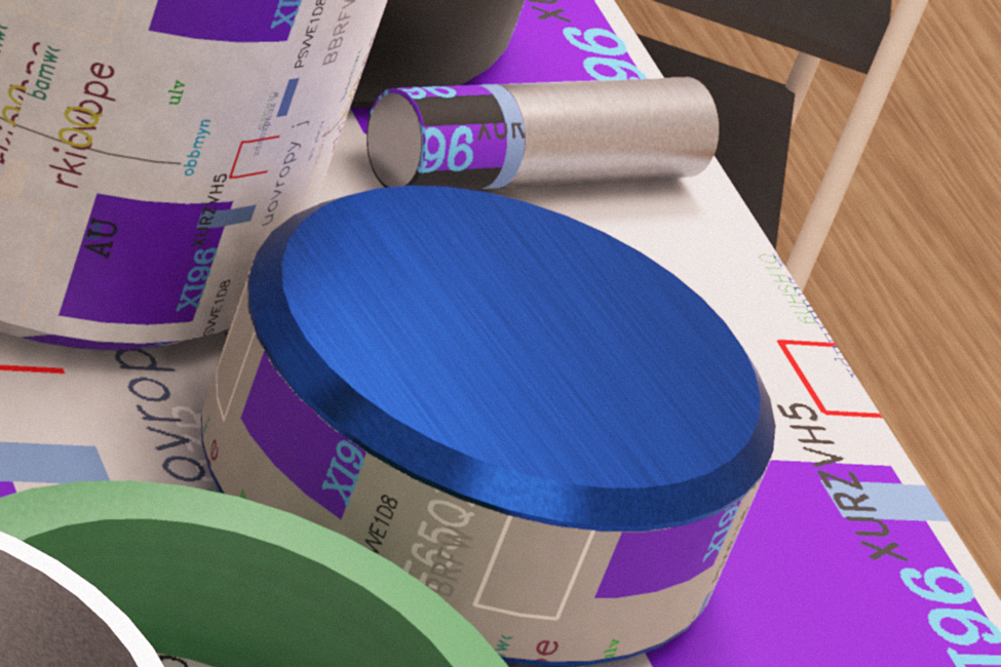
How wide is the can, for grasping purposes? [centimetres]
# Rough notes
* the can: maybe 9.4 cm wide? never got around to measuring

My estimate is 8.5 cm.

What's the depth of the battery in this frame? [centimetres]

The camera is 74.4 cm from the battery.

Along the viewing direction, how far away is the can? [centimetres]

Looks like 62.8 cm.

